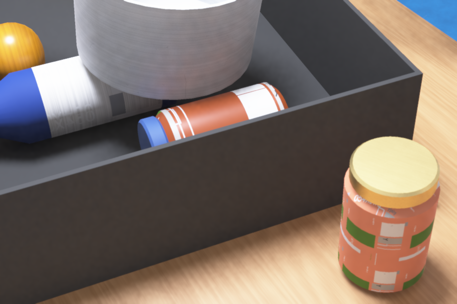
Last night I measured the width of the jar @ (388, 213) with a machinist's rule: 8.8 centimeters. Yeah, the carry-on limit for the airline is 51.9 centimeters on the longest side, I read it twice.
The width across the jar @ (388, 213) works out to 8.8 centimeters.
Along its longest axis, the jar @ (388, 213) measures 16 centimeters.
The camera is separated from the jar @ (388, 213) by 72.3 centimeters.
